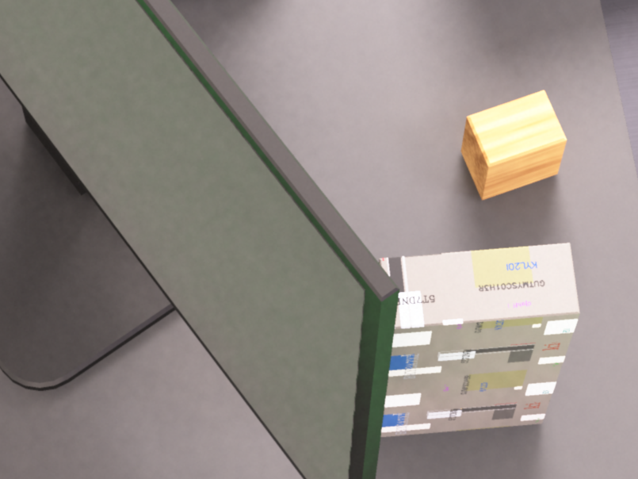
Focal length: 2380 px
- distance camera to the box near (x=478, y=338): 1.131 meters
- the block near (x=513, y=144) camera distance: 1.281 meters
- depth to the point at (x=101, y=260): 1.297 meters
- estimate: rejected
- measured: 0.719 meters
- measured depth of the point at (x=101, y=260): 0.719 meters
